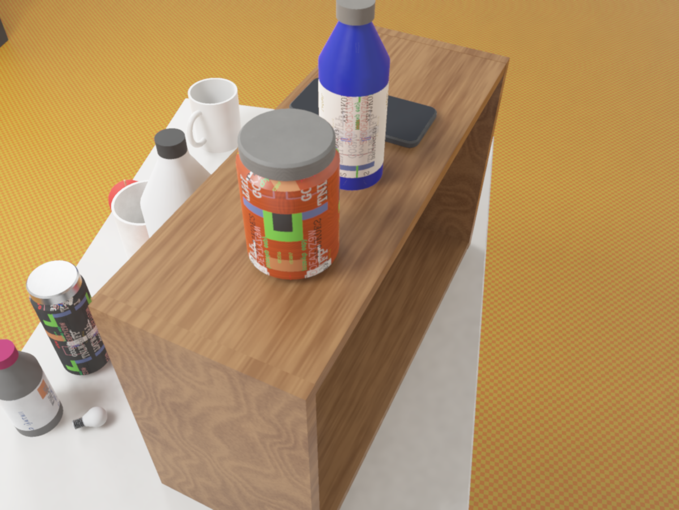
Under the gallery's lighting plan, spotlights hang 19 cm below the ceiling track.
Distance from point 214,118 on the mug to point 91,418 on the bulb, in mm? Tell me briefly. 531 mm
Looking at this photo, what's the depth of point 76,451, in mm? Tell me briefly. Approximately 756 mm.
